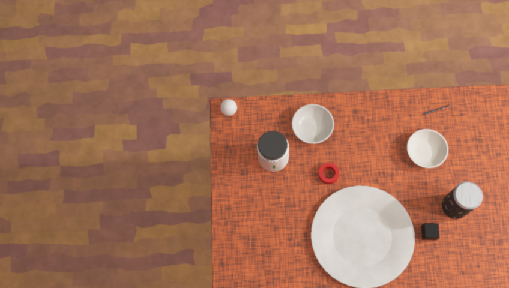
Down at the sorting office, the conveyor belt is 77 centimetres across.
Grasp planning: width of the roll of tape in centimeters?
5 centimetres
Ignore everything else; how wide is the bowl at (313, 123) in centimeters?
10 centimetres
